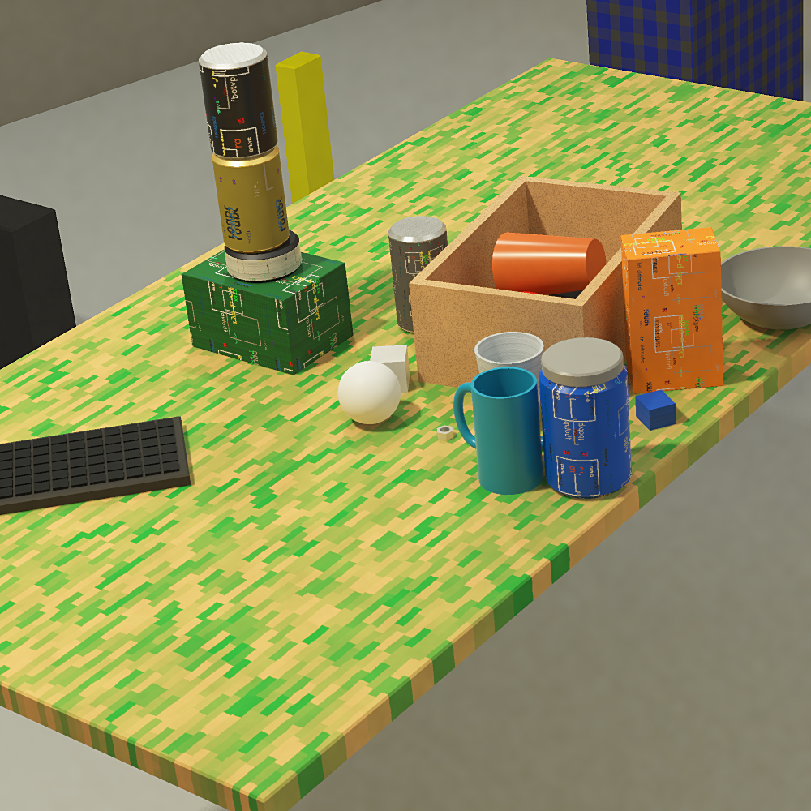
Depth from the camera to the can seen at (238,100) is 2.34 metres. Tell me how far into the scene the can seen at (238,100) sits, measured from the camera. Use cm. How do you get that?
Depth = 234.0 cm (from the question)
So the depth is 234.0 cm.
